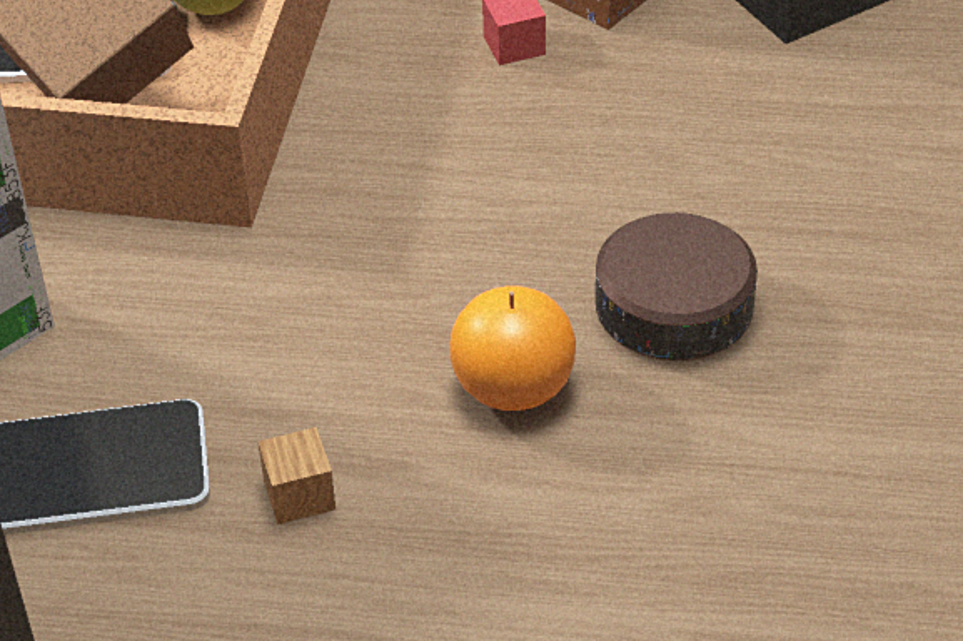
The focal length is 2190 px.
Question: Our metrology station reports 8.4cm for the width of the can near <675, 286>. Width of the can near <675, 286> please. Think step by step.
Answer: True span ≈ 8.4 cm (from the question)
There's nothing to calculate: the width is 8.4 cm.
